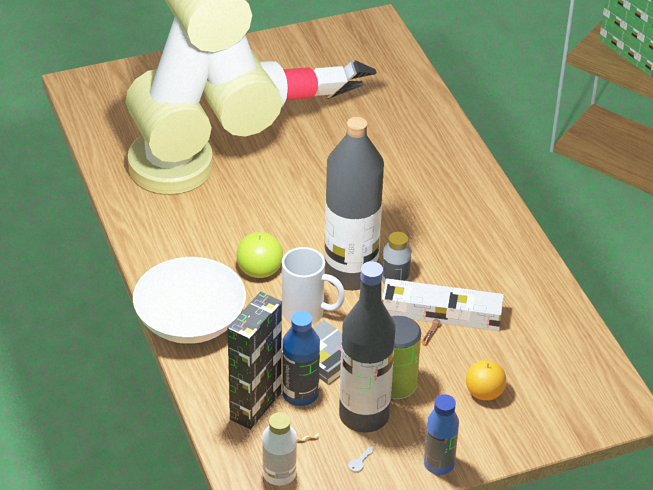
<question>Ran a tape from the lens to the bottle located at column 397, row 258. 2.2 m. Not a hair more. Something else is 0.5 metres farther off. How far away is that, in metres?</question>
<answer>2.7 metres</answer>
